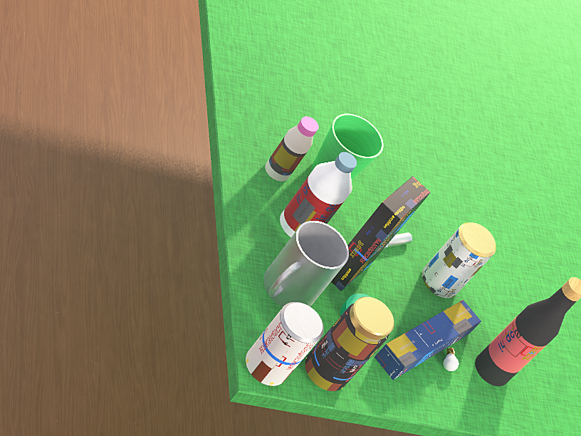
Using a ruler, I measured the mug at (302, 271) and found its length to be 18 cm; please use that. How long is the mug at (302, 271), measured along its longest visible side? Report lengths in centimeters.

18 cm

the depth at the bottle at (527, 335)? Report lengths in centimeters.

276 cm

